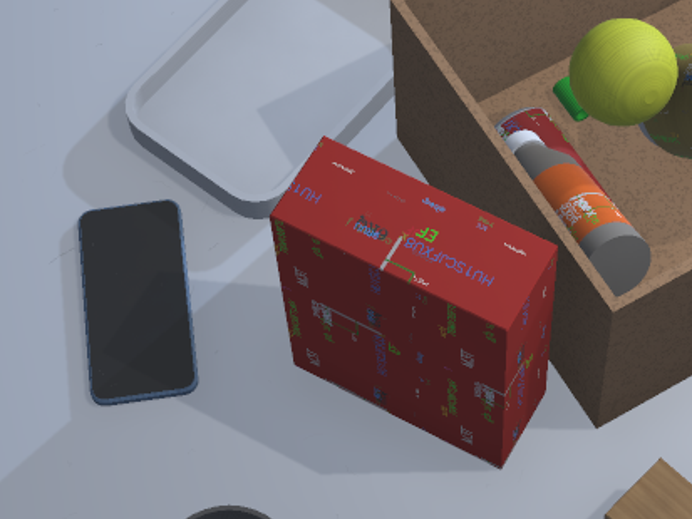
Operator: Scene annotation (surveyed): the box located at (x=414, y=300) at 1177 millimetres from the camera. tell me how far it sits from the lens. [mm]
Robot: 1177 millimetres.
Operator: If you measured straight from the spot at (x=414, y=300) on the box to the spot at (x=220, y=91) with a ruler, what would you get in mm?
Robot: 350 millimetres.
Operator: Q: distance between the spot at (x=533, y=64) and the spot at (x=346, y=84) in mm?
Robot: 135 millimetres.
